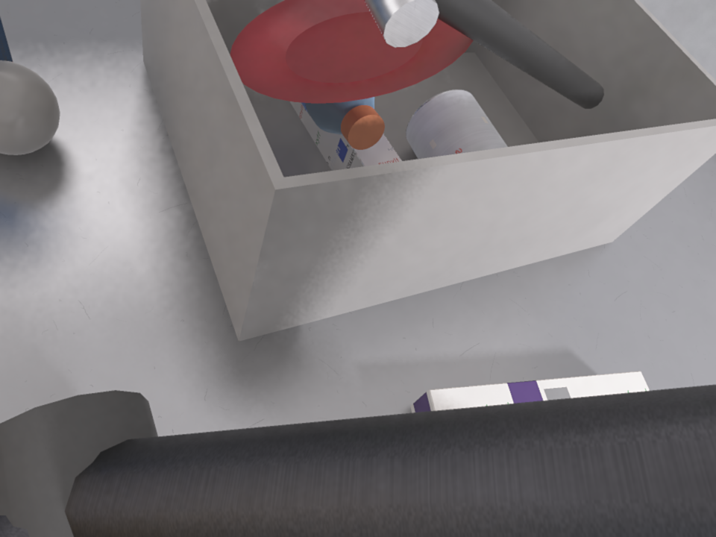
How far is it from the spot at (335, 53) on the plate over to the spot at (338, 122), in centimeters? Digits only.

5

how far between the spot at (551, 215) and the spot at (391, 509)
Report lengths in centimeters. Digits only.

31.6

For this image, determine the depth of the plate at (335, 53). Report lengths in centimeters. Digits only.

39.6

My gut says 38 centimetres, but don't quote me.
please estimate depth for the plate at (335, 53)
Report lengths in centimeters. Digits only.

39.6

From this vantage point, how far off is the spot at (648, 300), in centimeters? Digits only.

53.1

